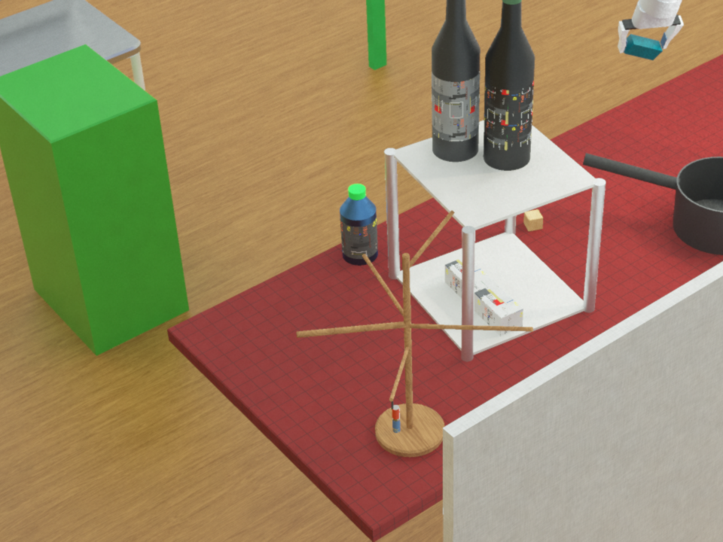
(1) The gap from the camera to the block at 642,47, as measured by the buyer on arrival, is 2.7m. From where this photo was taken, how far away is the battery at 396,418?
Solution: 1.85m
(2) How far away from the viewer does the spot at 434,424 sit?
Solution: 2.11m
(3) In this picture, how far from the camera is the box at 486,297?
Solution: 2.29m
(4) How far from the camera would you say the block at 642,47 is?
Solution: 2.7m
